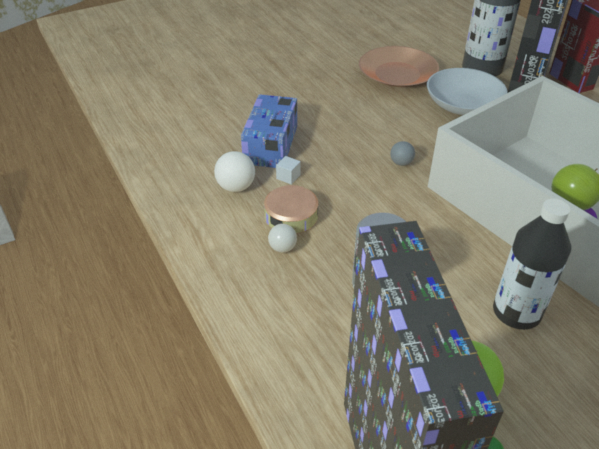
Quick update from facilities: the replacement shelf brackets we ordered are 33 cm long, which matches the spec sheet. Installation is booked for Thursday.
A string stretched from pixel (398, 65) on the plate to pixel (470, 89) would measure 17 cm.
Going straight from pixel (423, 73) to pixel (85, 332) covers 105.9 cm.
